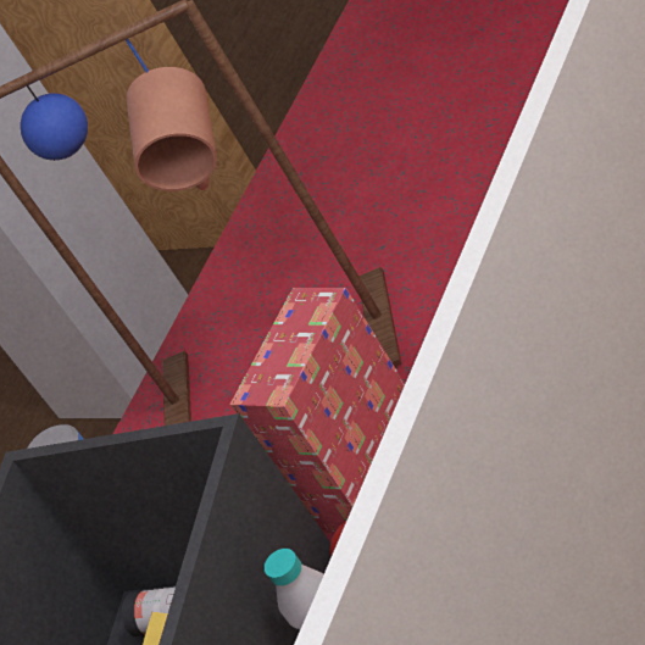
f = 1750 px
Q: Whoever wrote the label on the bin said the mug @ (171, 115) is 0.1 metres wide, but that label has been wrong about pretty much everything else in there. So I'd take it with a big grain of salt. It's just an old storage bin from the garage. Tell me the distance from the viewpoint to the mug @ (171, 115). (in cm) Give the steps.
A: Physical size ≈ 7.7 cm
Edges: (130, 135), (210, 125)
Size in the image = √((210 - 130)² + (135 - 125)²) = 81 px
Depth = focal length · physical size / size in the image = 1750 · 7.7 / 81 = 166.4 cm
